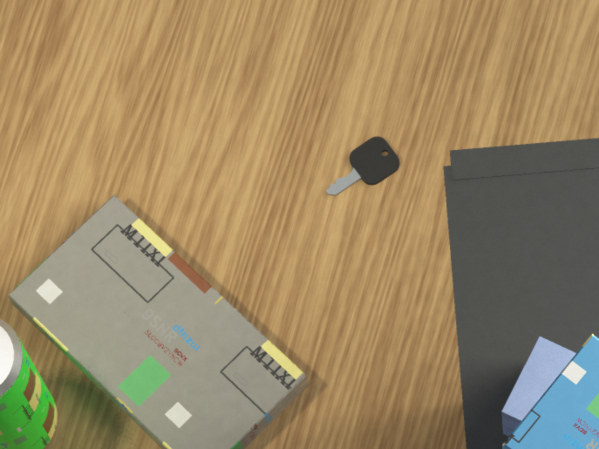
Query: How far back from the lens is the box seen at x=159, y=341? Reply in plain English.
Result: The camera depth at the box seen at x=159, y=341 is 1.81 meters.
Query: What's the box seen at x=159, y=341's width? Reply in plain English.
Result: The width across the box seen at x=159, y=341 works out to 0.09 meters.
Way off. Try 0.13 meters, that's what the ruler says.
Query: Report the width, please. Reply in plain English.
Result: The span of the box seen at x=159, y=341 from edge to edge is 0.13 meters.
